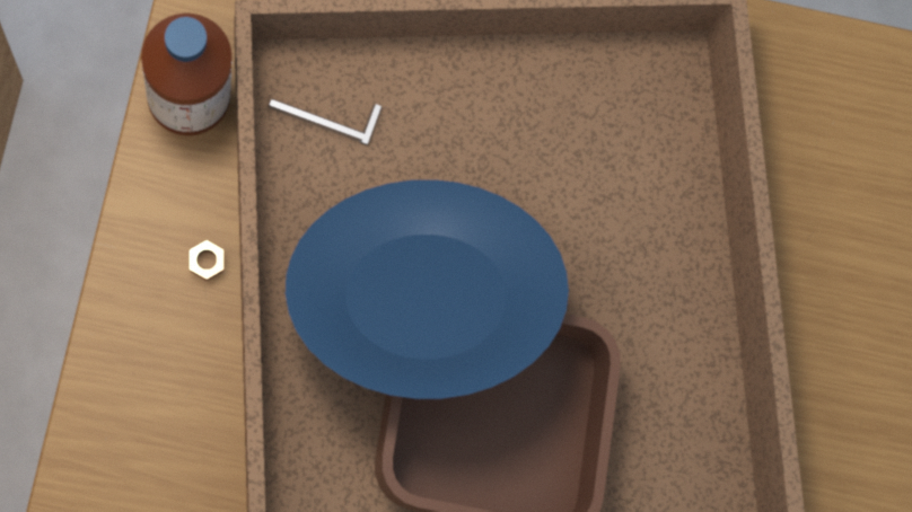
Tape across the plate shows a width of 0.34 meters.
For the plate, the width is 0.34 meters.
